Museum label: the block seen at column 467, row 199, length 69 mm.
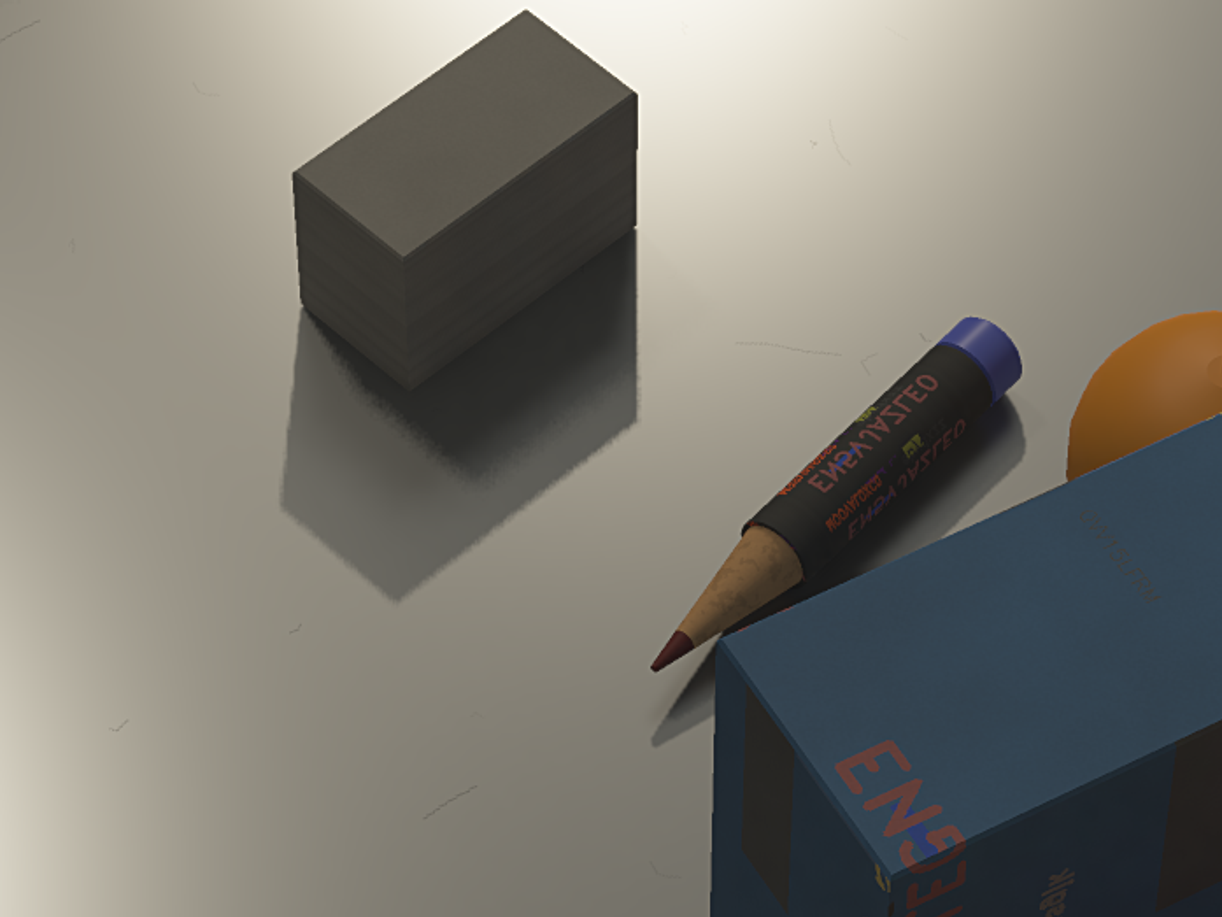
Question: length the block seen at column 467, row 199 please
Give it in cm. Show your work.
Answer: Actual size = 6.9 cm, as given
Answer: 6.9 cm
